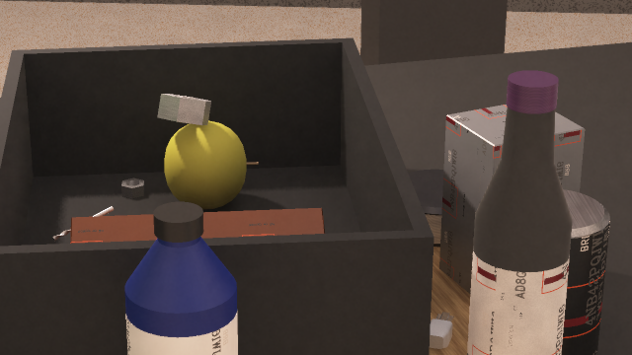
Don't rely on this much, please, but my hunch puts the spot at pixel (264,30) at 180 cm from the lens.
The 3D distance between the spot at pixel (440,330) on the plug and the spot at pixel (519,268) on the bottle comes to 15 cm.
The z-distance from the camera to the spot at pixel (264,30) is 431.1 cm.
